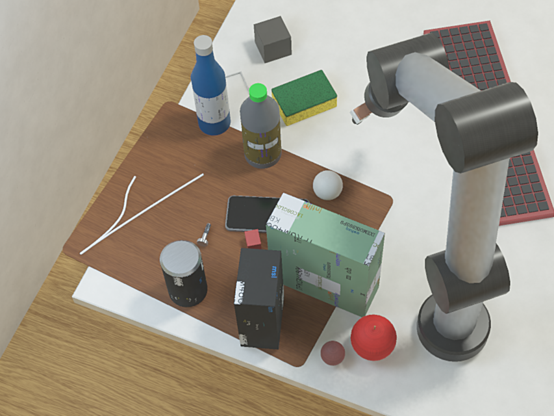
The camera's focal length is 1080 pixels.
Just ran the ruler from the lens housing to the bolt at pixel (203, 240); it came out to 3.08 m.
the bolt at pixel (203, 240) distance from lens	3.08 m
